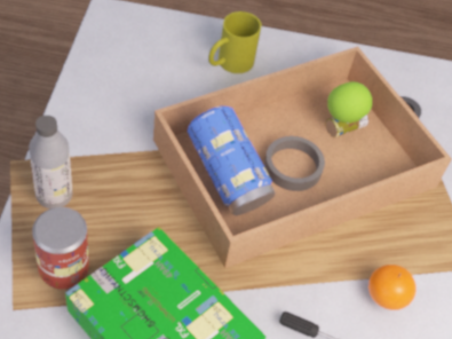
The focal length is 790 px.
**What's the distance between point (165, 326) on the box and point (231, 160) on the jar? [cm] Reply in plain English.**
Around 26.3 cm.

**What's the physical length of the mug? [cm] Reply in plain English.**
Looks like 10.5 cm.

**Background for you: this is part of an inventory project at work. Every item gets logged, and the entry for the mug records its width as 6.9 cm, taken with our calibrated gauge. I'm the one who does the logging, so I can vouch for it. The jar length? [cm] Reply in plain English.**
It's 16.1 cm long.

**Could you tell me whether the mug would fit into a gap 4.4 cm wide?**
No.

